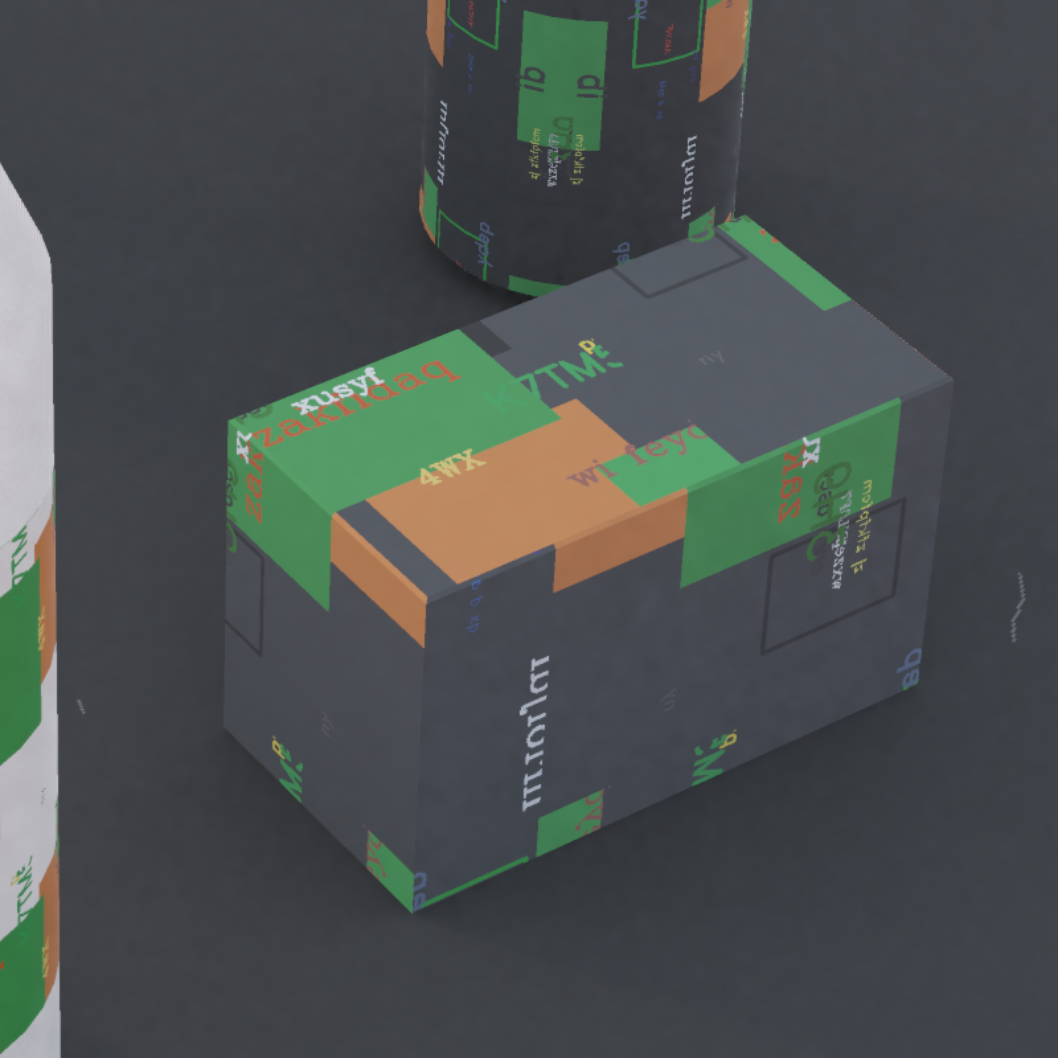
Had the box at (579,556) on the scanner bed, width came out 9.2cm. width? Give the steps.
True span ≈ 9.2 cm (your figure)
So the width is 9.2 cm.
